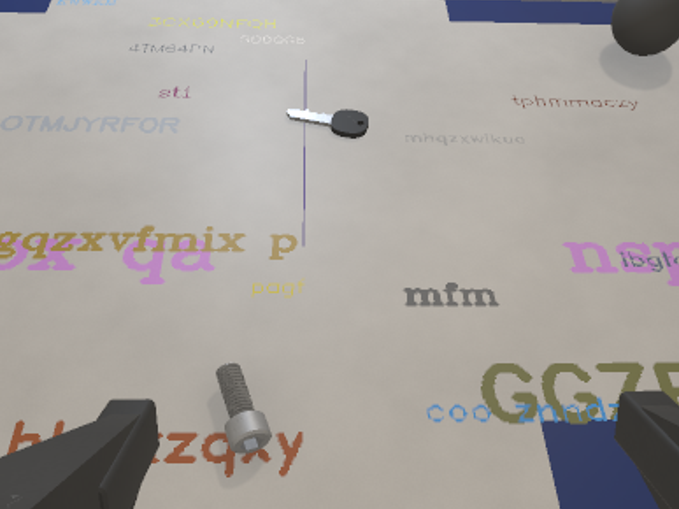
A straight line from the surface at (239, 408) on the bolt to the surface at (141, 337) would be 6.1 centimeters long.
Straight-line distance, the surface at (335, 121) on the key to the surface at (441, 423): 18.4 centimeters.
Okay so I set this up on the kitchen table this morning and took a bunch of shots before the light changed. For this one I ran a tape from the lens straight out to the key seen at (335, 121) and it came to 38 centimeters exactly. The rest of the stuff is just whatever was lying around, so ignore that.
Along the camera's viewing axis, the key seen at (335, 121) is 38 centimeters out.
